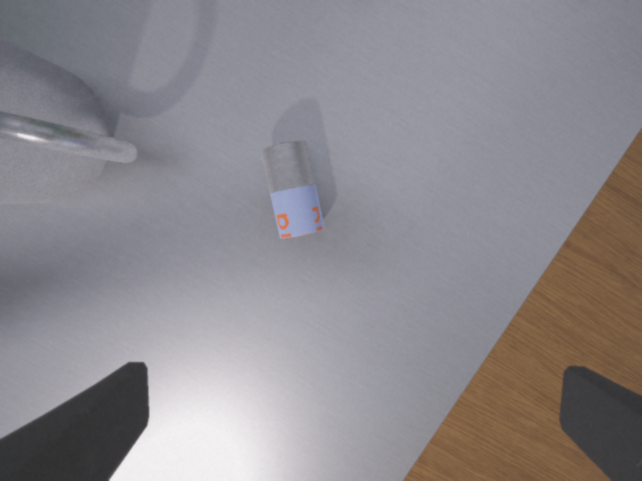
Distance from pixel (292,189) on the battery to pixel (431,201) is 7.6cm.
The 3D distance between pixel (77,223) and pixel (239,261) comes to 8.7cm.
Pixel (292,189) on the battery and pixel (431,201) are 7.6cm apart.
